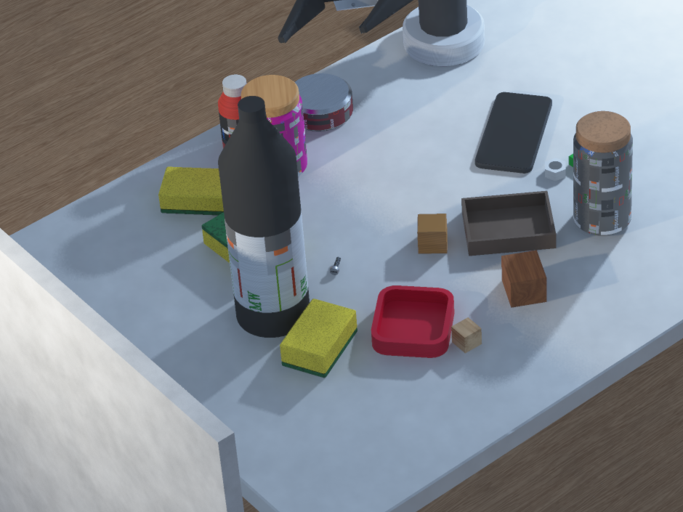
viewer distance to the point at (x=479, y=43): 3.28 meters
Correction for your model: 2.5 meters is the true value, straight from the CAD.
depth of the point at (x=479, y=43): 2.5 meters
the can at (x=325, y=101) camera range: 2.42 meters
